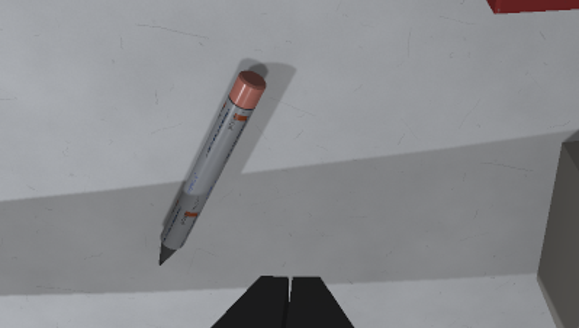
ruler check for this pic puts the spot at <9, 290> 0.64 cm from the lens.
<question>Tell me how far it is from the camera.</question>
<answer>Roughly 38 cm. The 0.64 cm figure must have the wrong number or unit.</answer>
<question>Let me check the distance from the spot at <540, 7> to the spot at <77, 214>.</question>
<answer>24.3 cm</answer>
